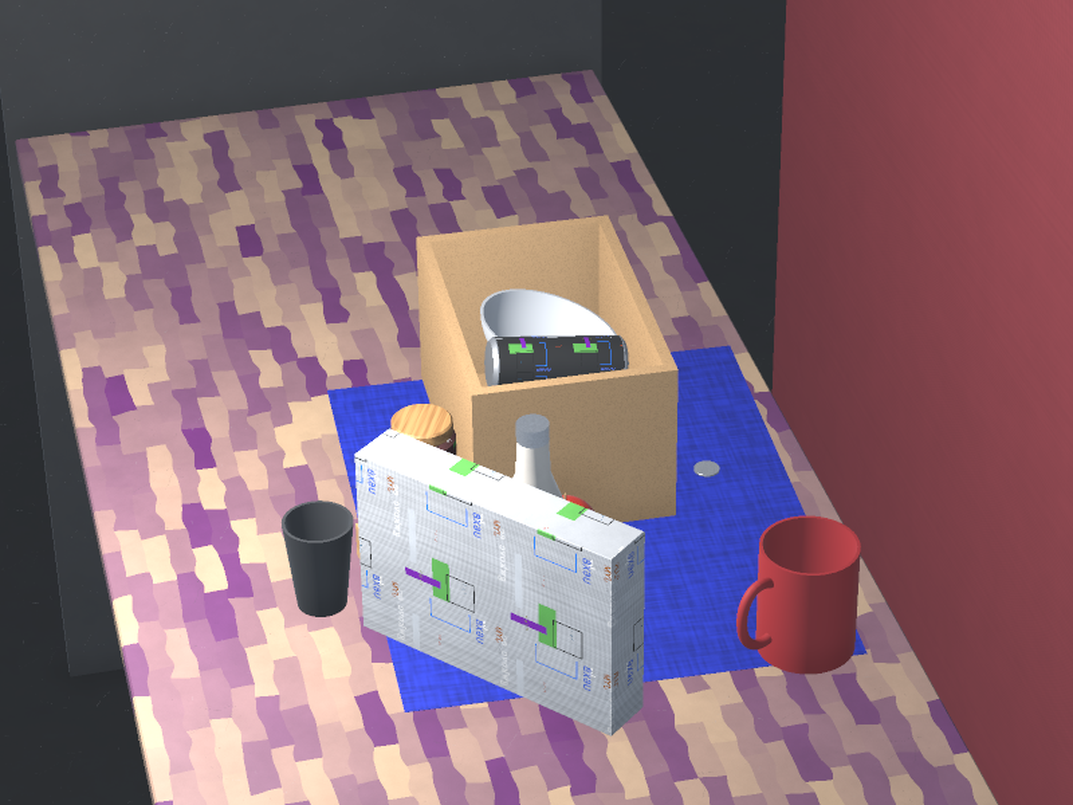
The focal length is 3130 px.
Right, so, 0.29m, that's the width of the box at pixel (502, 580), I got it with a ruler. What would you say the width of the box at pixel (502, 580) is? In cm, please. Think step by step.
Physical span ≈ 29.0 cm (your figure)
Answer: 29.0 cm
